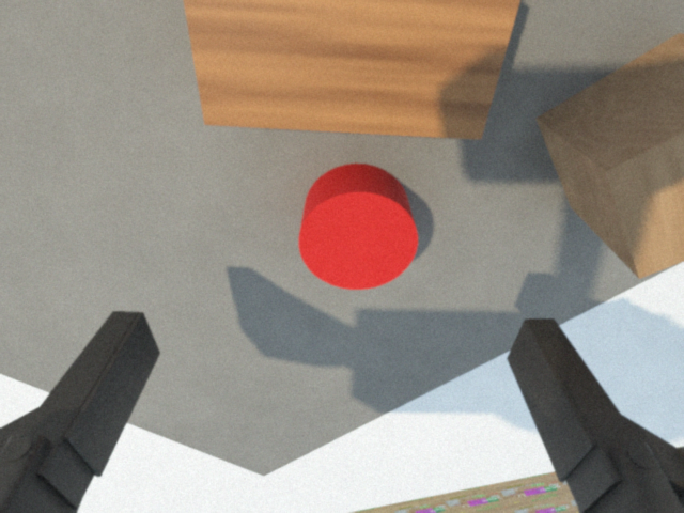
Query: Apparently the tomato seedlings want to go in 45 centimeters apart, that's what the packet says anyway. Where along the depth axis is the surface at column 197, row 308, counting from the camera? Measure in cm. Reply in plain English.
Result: 16.4 cm.
